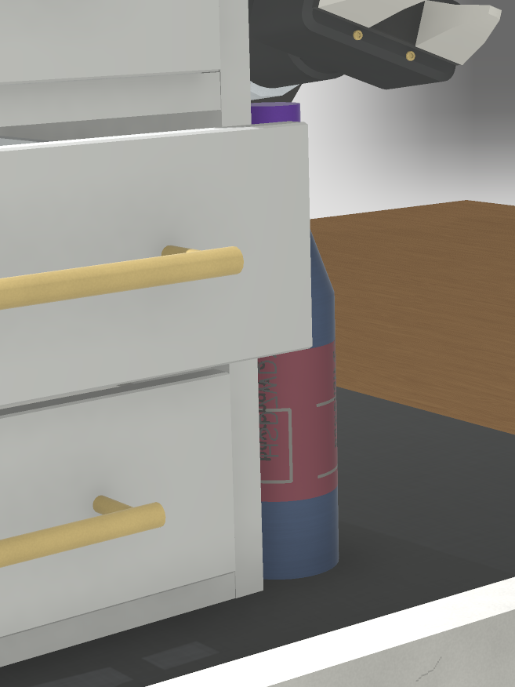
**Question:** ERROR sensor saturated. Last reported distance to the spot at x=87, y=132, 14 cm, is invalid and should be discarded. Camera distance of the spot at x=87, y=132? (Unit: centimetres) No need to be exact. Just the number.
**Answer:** 86

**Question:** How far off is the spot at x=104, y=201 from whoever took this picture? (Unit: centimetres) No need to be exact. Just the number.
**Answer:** 66

